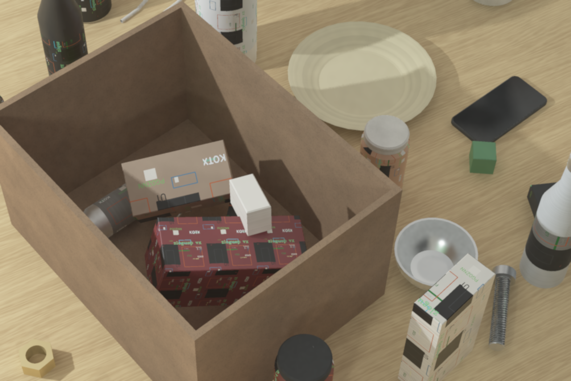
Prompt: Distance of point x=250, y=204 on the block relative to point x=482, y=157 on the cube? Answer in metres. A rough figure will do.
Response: 0.4 meters.

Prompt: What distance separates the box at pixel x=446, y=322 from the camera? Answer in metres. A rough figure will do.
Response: 1.3 meters.

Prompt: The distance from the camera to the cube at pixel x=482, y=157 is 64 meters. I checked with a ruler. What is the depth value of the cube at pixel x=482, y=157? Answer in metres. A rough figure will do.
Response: About 1.6 meters, going by the photo. Is 64 meters a typo?

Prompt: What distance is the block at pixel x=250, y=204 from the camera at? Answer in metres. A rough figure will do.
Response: 1.3 meters.

